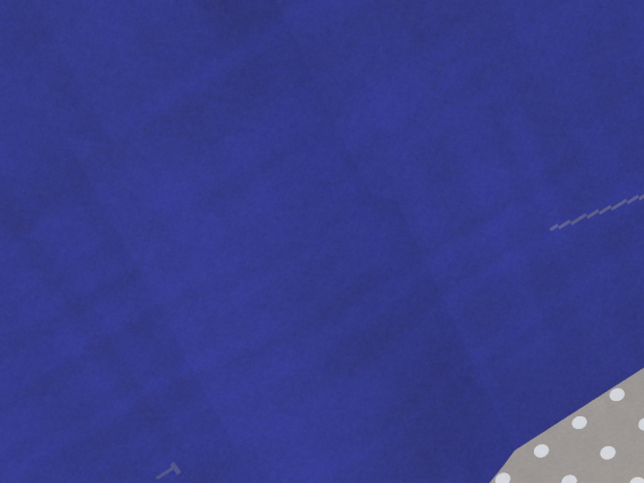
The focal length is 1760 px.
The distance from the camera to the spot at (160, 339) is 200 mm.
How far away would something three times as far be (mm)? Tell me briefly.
That would be 600 mm.
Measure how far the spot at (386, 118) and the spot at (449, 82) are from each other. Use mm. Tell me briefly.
I get 8 mm.
